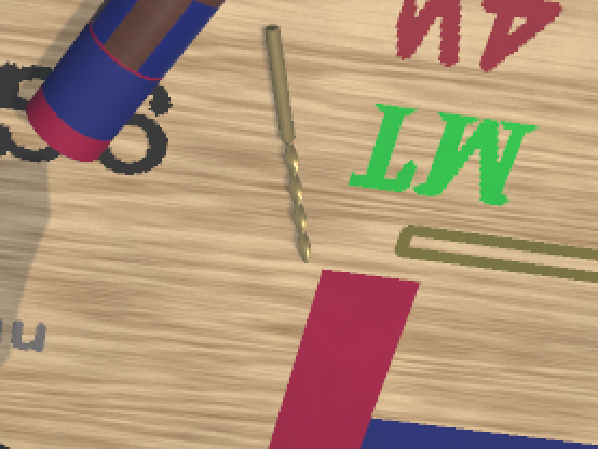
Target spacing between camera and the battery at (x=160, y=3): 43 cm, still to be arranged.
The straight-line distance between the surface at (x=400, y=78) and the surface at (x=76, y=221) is 8 cm.
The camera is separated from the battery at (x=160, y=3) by 22 cm.
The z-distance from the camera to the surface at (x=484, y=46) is 25 cm.
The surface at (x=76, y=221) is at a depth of 27 cm.
